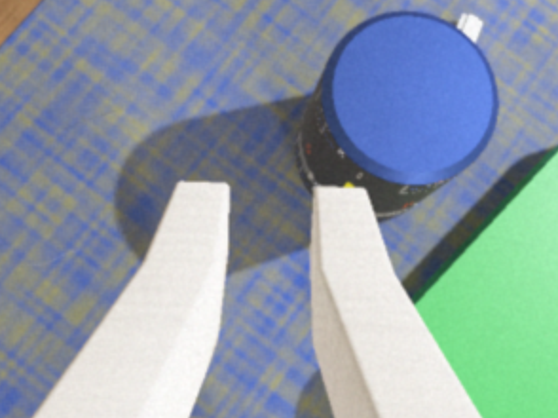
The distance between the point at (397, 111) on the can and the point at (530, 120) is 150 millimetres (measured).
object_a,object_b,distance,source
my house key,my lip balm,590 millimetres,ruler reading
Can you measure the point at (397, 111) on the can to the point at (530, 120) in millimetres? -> 150 millimetres
